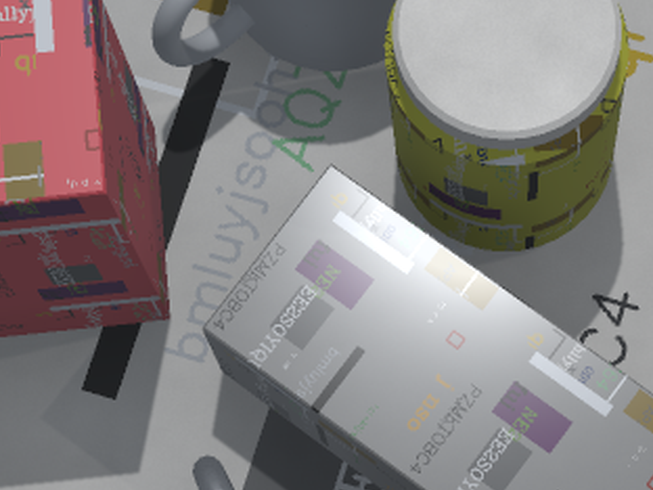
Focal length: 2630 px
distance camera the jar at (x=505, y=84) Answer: 81.7 centimeters
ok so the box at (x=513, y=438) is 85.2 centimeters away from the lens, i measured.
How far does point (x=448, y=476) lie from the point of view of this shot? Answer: 85 centimeters
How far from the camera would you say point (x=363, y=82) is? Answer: 95.9 centimeters
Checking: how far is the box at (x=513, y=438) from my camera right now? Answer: 85.2 centimeters
